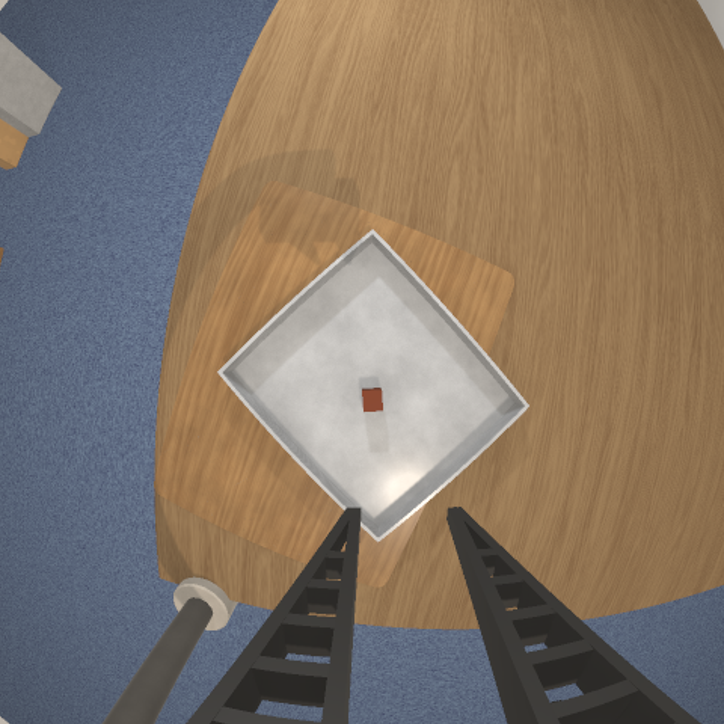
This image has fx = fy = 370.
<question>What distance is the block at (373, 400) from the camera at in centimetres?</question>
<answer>Approximately 40cm</answer>
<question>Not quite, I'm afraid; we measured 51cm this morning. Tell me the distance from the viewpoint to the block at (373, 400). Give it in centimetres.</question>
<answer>51cm</answer>
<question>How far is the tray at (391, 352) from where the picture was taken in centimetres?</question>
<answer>Approximately 55cm</answer>
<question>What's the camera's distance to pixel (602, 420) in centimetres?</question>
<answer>Approximately 55cm</answer>
